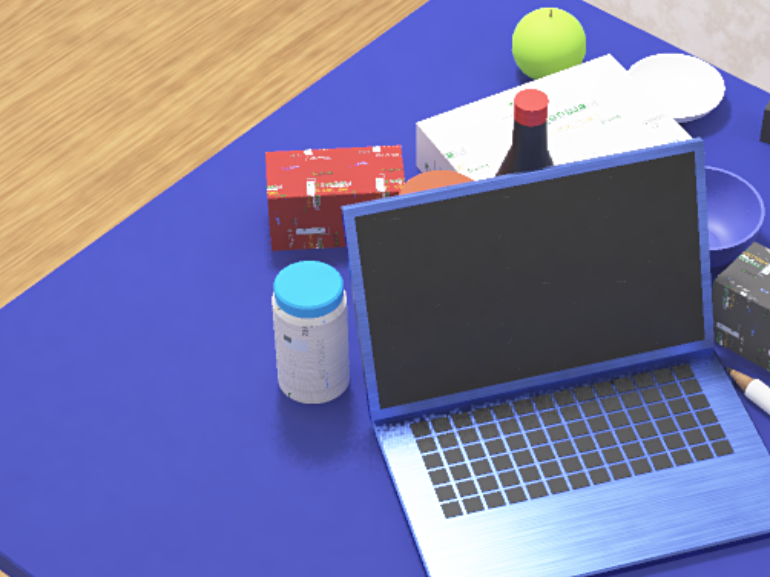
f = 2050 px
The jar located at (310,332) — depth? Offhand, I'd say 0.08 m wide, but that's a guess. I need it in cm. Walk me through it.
Actual span ~ 6.2 cm
Opposite edges: (275, 334), (347, 329)
Apparent span = sqrt((347 - 275)**2 + (334 - 329)**2) = 72 px
Distance = focal length * actual span / apparent span = 2050 * 6.2 / 72 = 176.5 cm
